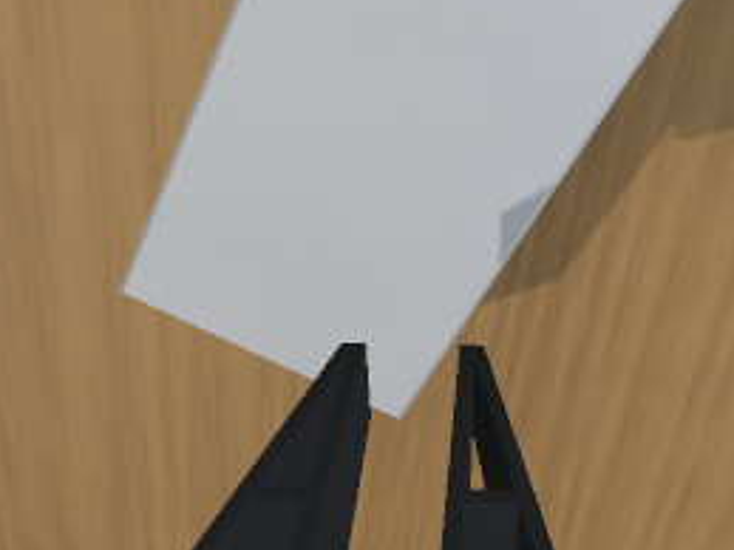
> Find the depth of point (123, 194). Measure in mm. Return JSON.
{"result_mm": 158}
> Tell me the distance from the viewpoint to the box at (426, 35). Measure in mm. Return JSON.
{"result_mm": 106}
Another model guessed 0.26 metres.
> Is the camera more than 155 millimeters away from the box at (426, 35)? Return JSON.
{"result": false}
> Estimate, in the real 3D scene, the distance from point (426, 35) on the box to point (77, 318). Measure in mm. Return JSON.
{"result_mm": 99}
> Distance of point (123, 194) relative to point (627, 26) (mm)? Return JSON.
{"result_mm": 93}
